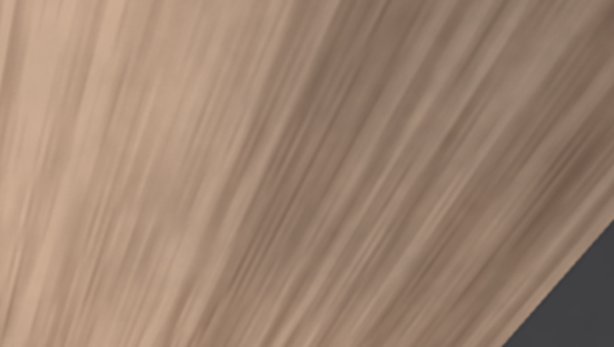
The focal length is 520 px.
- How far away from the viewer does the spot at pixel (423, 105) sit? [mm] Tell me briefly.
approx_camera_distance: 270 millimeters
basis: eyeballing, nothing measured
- 223 millimeters, roughly.
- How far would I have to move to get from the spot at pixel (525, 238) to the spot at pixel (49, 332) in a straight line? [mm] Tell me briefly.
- Close to 230 millimeters.
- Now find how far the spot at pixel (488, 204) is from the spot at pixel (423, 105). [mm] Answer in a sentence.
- They're about 58 millimeters apart.
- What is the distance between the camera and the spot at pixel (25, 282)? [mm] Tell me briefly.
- 230 millimeters.
